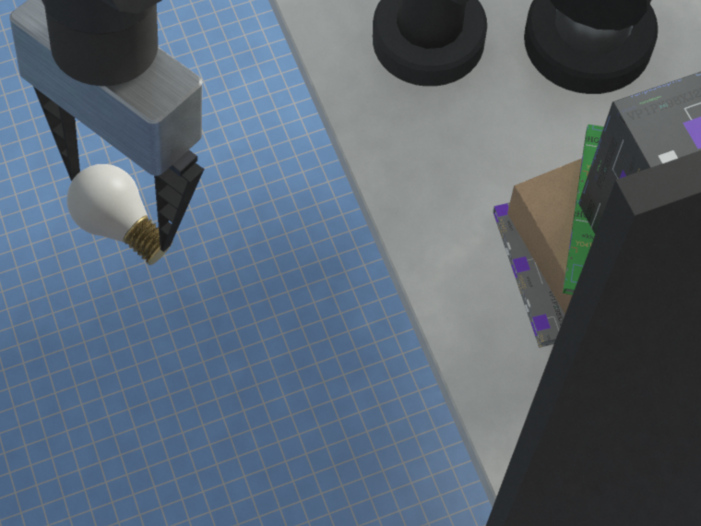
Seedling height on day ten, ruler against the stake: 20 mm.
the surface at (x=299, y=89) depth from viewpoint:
2339 mm
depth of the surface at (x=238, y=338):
2133 mm
